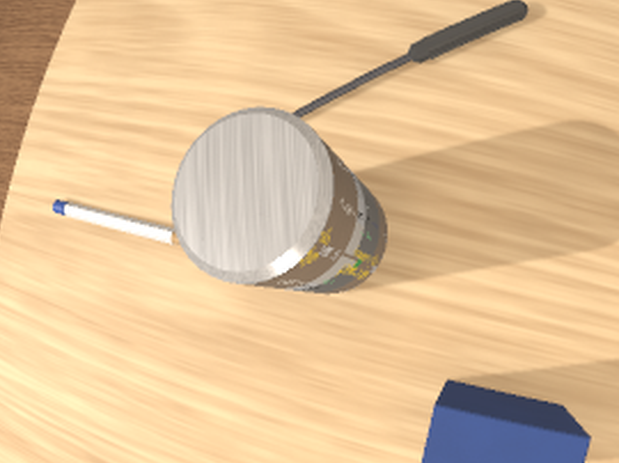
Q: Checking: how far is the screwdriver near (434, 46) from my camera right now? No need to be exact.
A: 30 cm.
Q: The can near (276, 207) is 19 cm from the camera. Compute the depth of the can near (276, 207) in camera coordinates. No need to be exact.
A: 19 cm.
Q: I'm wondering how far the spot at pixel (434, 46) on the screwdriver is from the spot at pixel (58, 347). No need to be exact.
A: 32 cm.
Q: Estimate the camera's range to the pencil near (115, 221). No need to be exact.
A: 35 cm.
